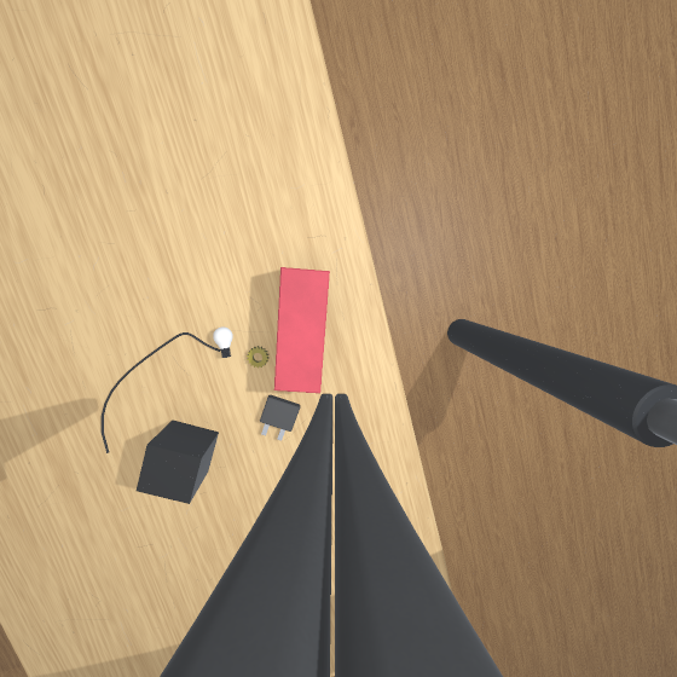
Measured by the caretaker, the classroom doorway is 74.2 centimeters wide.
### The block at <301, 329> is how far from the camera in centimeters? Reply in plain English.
Close to 40.1 centimeters.

